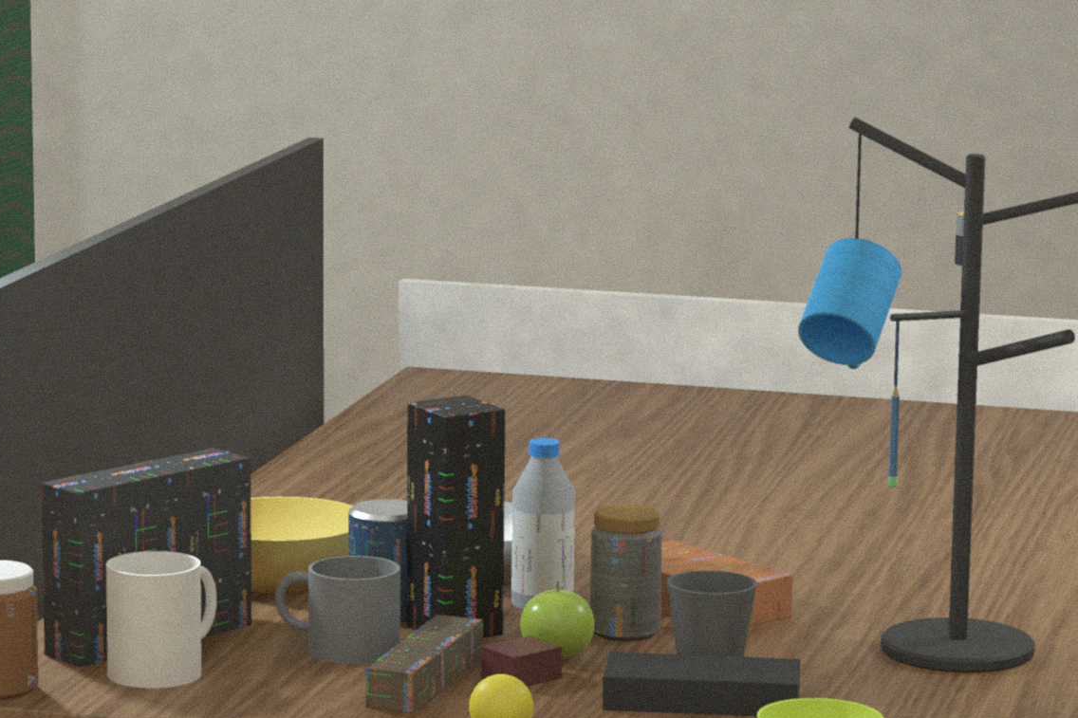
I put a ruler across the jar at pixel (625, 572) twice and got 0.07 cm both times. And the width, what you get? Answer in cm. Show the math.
0.07 cm can't be right, so I'll go by the picture.
Depth ≈ 366.3 cm
Endpoints: (590, 571), (660, 573)
Apparent span = √((660 - 590)² + (573 - 571)²) = 70 px
Focal length ≈ 3810 px
Actual span = depth × apparent span / focal length = 366.3 × 70 / 3810 = 6.7 cm
